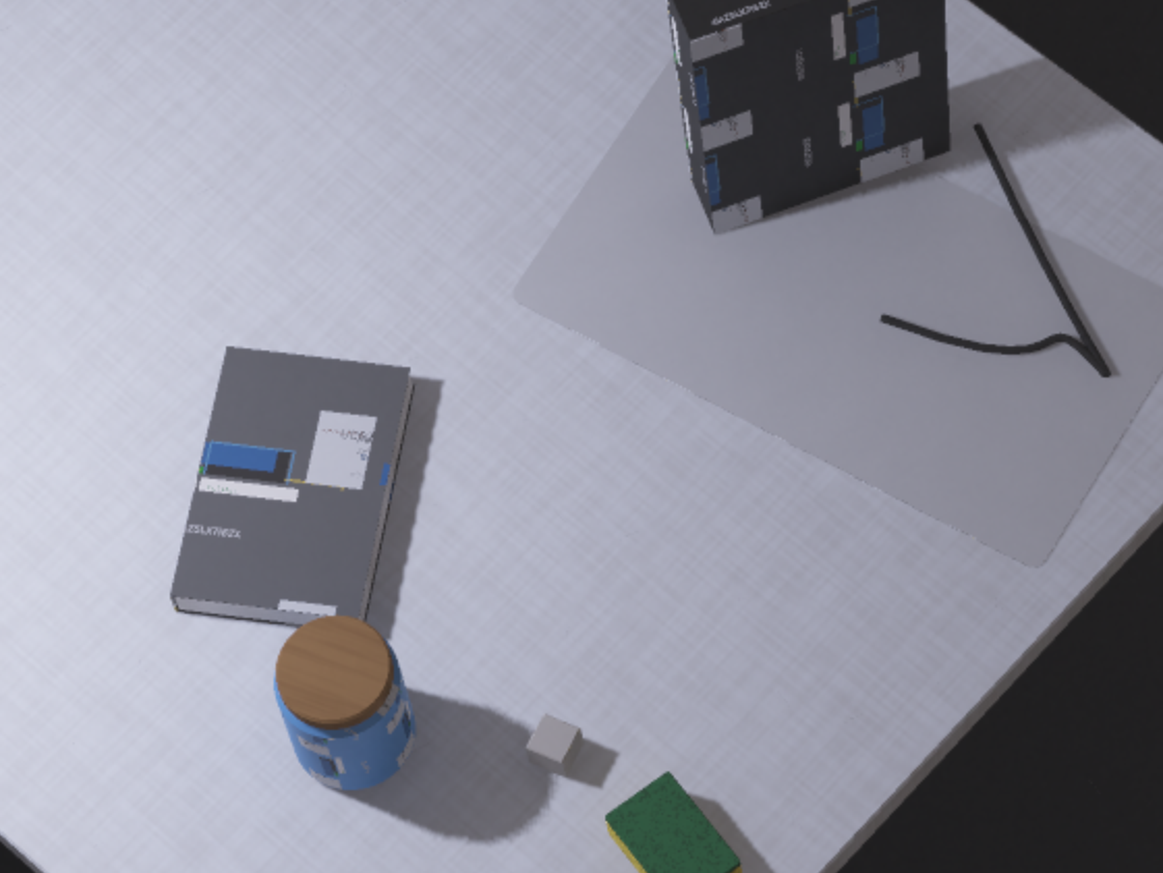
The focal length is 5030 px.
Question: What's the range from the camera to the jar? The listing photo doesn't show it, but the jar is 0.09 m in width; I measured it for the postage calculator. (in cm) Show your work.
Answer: Actual span = 9.0 cm (given)
Endpoints: (284, 722), (402, 683)
Span in pixels = sqrt((402 - 284)**2 + (722 - 683)**2) = 124 px
Distance = focal length * actual span / span in pixels = 5030 * 9.0 / 124 = 365.1 cm
